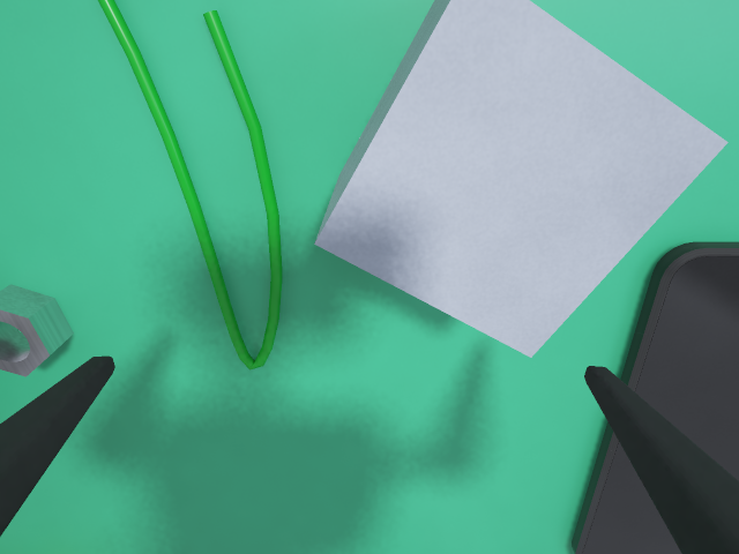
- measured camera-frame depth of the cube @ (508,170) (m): 0.082
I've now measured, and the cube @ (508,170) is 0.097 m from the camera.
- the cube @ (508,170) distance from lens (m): 0.097
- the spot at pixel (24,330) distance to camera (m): 0.177
